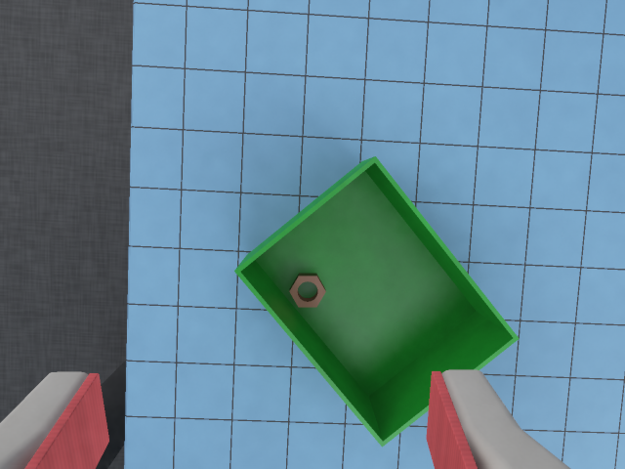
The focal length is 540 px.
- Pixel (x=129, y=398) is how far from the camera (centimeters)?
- 45.8 centimeters
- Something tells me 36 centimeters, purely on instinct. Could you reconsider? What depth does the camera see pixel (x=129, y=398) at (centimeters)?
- 45.8 centimeters
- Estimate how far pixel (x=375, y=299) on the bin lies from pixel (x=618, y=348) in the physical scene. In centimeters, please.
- 21.7 centimeters
